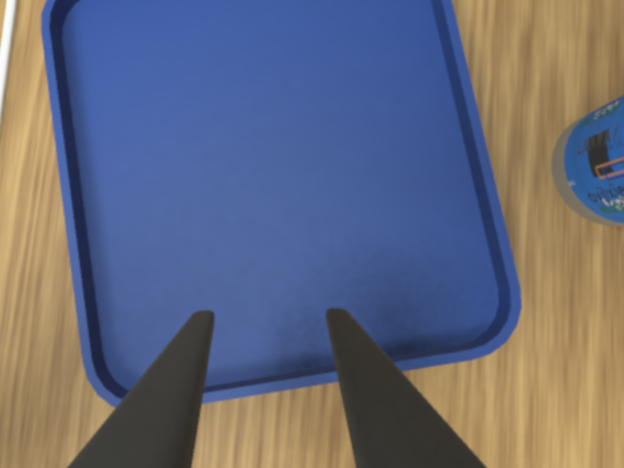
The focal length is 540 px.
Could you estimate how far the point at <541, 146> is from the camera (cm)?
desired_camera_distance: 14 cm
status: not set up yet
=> 31.9 cm.
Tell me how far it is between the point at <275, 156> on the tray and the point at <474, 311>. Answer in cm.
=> 14.1 cm.
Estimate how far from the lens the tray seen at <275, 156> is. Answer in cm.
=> 31.2 cm.
